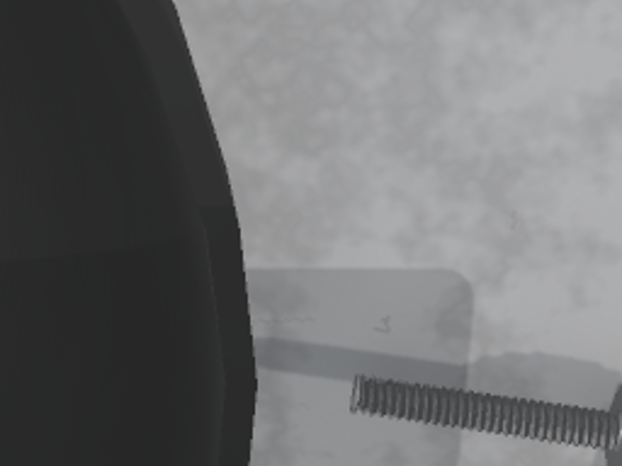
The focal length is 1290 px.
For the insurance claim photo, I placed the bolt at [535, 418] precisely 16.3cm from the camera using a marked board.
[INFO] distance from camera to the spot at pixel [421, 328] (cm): 16.7
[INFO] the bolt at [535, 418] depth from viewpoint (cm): 16.3
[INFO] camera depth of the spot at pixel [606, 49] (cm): 14.6
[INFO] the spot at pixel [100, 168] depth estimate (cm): 13.6
